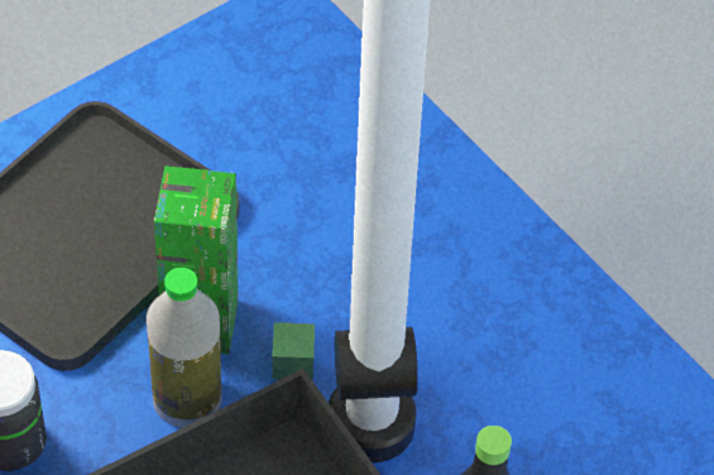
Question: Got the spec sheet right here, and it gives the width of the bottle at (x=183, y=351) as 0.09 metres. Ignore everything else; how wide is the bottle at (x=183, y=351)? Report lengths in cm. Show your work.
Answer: Actual size ≈ 9.0 cm, as given
No estimate is needed, so the answer is 9.0 cm.
